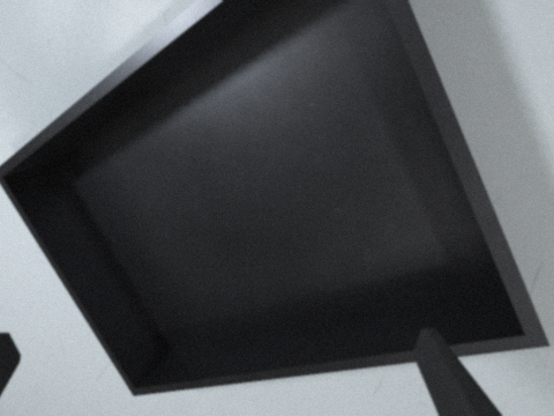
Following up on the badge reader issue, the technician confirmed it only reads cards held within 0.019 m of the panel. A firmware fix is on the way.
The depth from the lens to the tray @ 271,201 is 0.226 m.
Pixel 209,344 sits 0.283 m from the camera.
